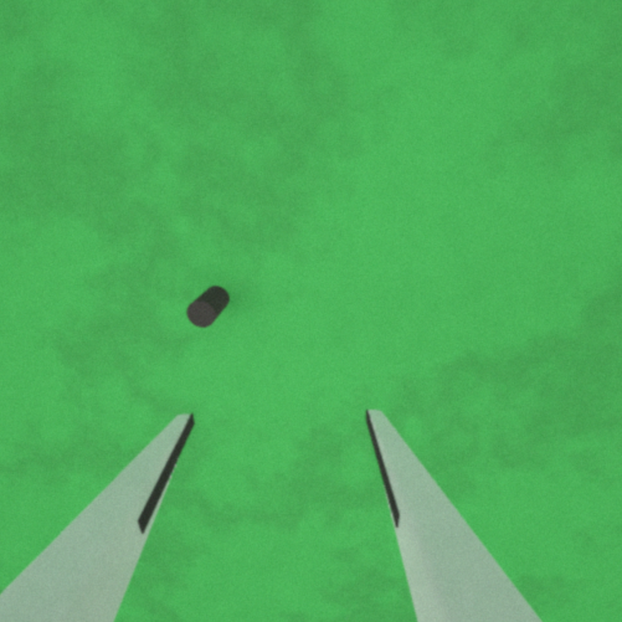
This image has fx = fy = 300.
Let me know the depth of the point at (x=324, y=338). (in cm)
approx. 22.2 cm
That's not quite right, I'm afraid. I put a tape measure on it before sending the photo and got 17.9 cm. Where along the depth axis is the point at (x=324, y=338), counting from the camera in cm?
17.9 cm
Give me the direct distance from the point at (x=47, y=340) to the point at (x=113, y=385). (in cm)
approx. 4.7 cm
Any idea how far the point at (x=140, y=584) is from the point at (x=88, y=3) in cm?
approx. 41.9 cm
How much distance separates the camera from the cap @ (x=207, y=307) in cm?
approx. 14.6 cm
